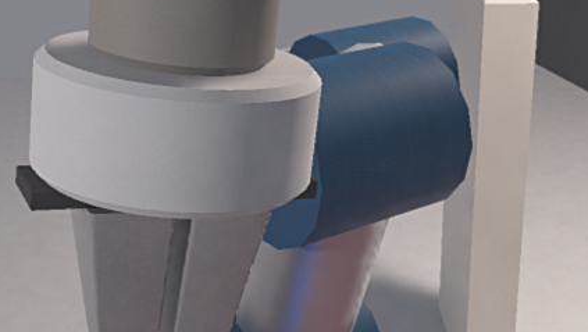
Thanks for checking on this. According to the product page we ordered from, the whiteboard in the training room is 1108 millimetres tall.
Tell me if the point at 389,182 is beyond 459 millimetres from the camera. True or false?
True.
